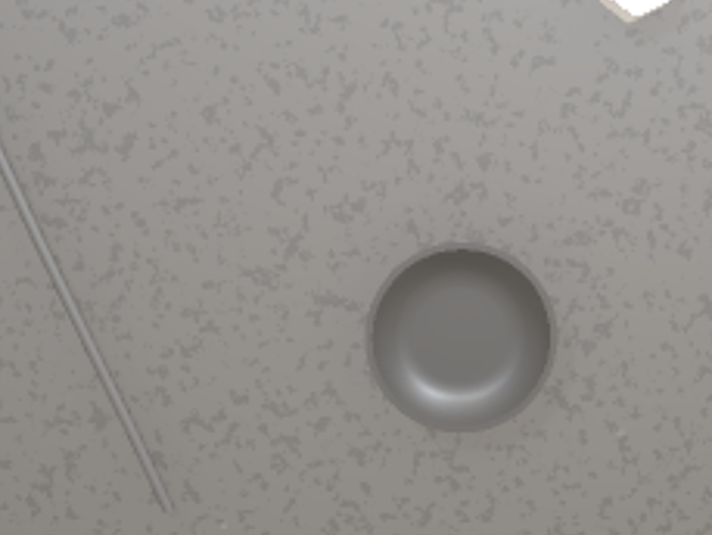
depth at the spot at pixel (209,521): 39.5 cm
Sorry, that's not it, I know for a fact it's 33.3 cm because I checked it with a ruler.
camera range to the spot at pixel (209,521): 33.3 cm
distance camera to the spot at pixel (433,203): 32 cm
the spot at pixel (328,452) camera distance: 32.8 cm
